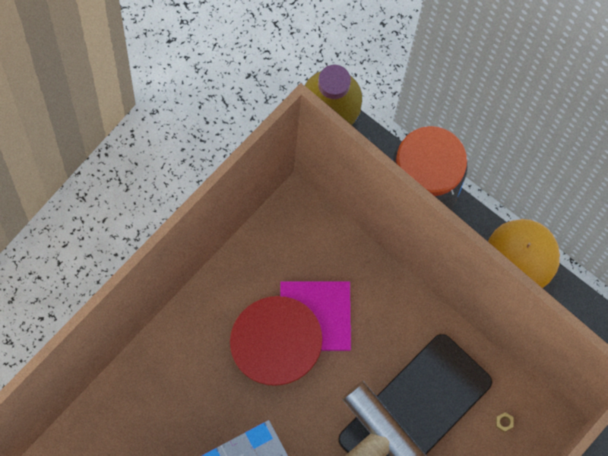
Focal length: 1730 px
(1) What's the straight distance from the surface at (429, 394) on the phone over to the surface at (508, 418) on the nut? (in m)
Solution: 0.08 m
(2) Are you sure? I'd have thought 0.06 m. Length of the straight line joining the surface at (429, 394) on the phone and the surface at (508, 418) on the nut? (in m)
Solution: 0.08 m
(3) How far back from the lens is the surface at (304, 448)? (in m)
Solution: 1.67 m
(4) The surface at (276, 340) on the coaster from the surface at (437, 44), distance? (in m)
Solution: 0.57 m
